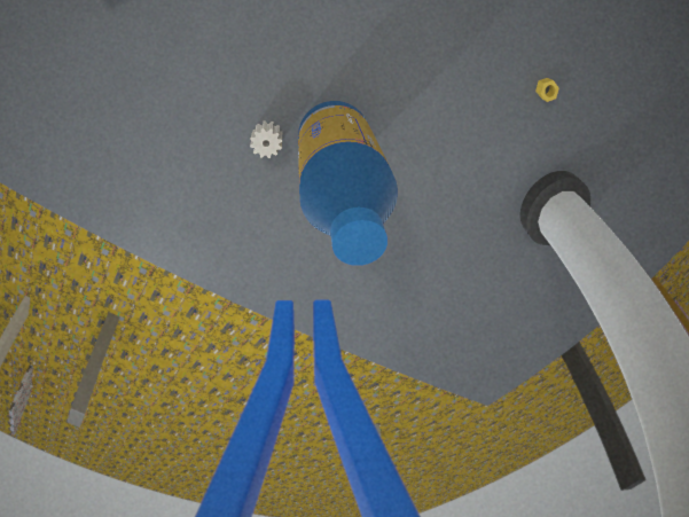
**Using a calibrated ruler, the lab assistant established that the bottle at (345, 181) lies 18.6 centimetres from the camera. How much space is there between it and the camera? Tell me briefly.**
That's given as 18.6 centimetres.

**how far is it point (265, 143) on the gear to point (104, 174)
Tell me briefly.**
I get 14.3 centimetres.

